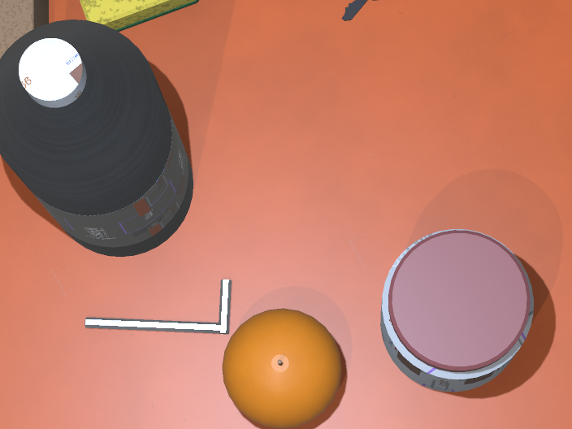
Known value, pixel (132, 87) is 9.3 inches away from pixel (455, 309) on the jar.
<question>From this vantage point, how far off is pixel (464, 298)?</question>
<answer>47.4 inches</answer>
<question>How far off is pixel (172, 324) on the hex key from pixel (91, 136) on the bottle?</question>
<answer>10.5 inches</answer>
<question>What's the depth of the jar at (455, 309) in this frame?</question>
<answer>47.3 inches</answer>
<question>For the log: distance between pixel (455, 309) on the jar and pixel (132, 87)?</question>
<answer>9.3 inches</answer>
